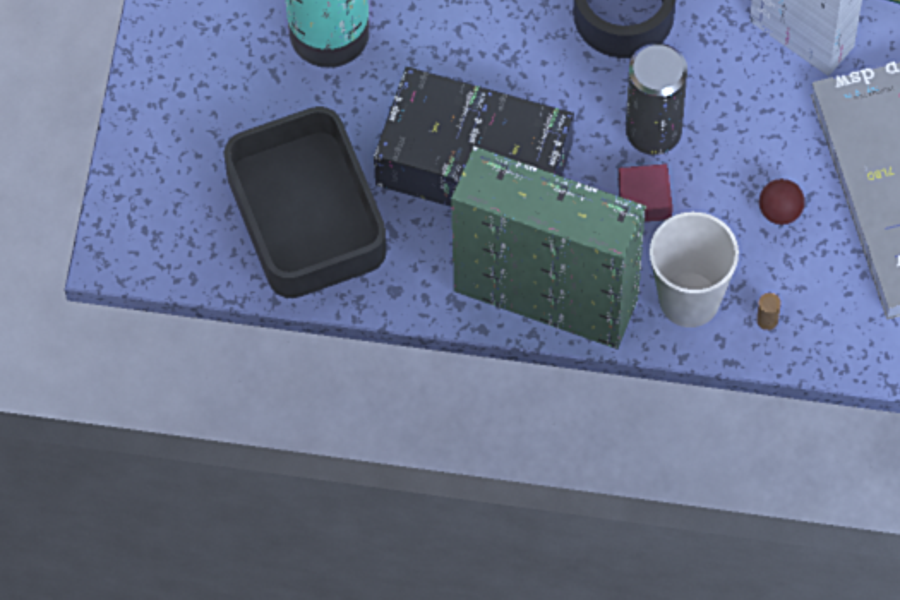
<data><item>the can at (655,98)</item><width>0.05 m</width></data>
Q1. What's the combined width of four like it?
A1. 0.2 m.

